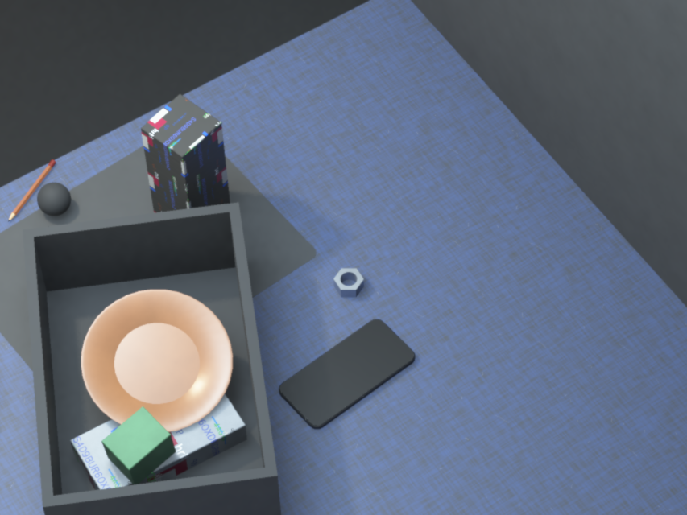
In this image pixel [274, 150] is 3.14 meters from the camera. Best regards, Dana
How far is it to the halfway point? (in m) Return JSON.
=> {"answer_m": 1.57}
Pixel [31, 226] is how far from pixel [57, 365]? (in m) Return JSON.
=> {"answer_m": 0.24}
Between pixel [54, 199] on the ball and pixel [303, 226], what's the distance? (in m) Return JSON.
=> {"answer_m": 0.34}
